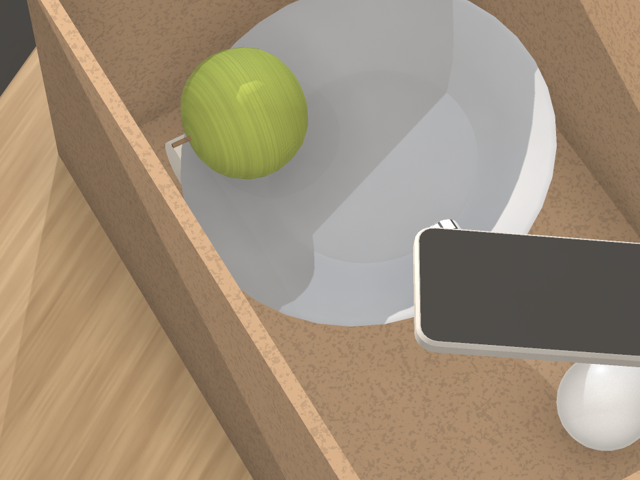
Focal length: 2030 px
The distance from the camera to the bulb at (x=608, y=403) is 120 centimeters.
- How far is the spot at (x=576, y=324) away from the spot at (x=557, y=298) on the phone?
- 1.9 centimeters
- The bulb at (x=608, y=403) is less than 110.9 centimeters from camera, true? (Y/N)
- N
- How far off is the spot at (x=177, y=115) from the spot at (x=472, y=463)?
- 31.9 centimeters
